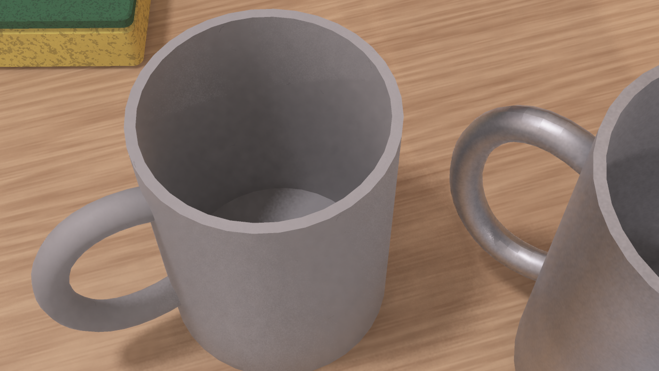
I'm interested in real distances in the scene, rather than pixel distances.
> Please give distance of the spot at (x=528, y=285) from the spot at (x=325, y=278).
9.8cm.
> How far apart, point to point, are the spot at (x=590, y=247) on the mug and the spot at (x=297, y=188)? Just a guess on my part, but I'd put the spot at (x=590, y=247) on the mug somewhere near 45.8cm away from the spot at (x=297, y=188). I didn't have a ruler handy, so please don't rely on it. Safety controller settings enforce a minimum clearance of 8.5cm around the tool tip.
13.8cm.
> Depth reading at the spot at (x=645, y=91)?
23.1cm.
